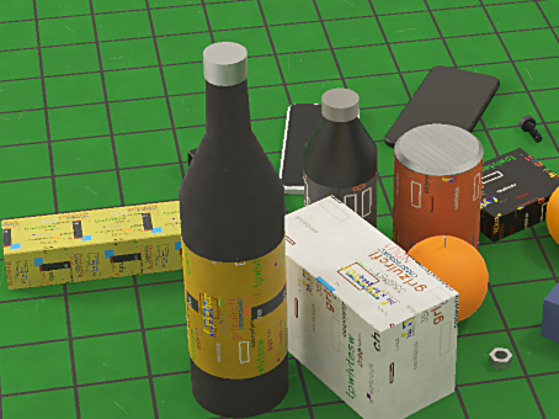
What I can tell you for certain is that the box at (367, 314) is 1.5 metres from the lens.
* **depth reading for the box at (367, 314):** 1.5 metres.
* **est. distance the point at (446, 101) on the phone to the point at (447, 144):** 0.3 metres.
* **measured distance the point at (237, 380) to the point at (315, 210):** 0.2 metres.
